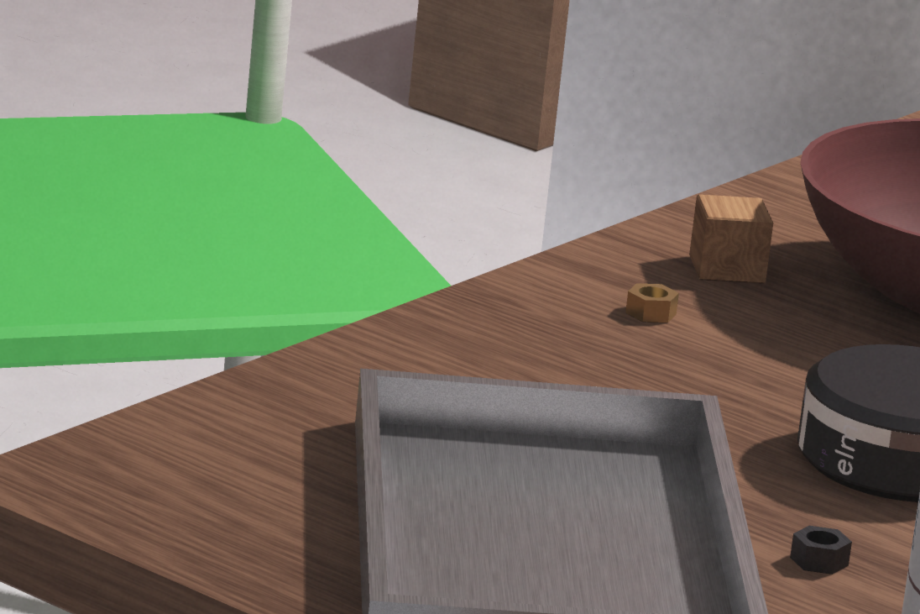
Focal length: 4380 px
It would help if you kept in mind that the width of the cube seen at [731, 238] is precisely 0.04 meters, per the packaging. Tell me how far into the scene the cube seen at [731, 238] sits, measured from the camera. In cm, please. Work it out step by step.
Physical size: about 4.0 cm, as given
Edge pixels: (692, 236), (770, 241)
Size in pixels = sqrt((770 - 692)^2 + (241 - 236)^2) = 78 px
Depth = focal length * physical size / size in pixels = 4380 * 4.0 / 78 = 224.6 cm
